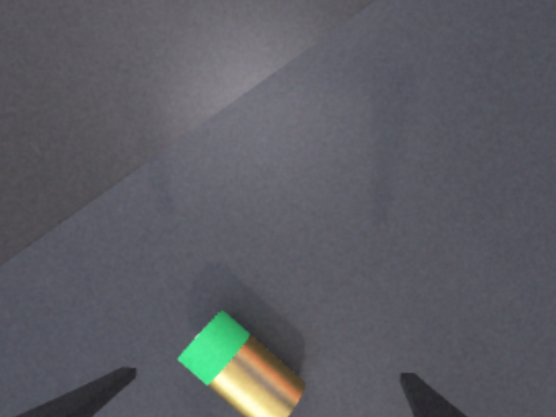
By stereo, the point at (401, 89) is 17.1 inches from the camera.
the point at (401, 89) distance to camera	17.1 inches
